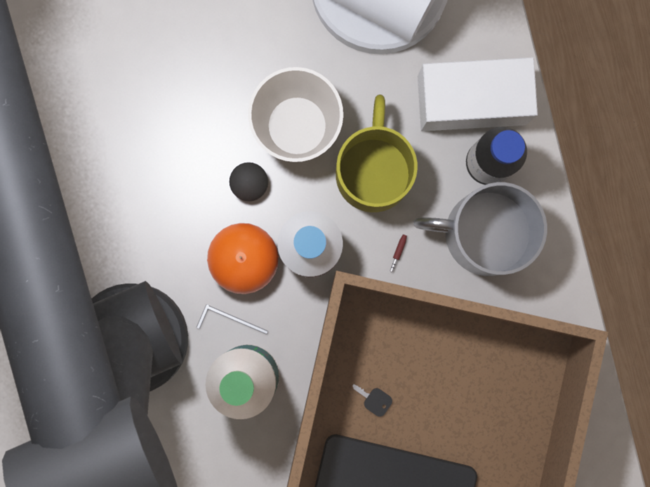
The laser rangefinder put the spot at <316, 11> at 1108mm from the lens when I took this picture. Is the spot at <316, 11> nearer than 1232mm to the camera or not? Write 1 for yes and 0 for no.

1

